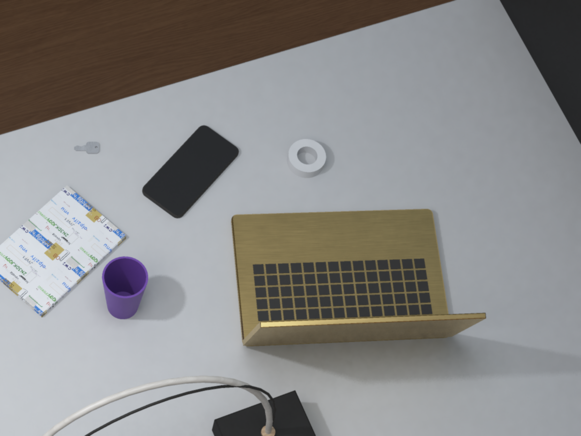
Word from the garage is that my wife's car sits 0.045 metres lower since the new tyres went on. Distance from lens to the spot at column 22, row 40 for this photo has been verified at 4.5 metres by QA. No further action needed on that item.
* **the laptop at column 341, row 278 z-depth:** 3.26 metres
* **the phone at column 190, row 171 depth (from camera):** 3.33 metres
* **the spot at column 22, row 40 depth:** 4.5 metres
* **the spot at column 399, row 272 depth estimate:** 3.28 metres
